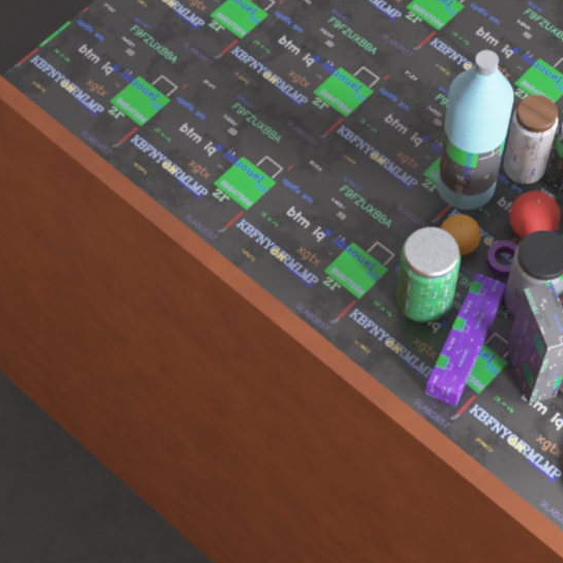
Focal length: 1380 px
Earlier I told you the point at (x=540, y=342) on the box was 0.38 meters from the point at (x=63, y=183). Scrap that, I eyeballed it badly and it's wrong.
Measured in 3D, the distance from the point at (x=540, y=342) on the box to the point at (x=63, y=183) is 0.65 meters.
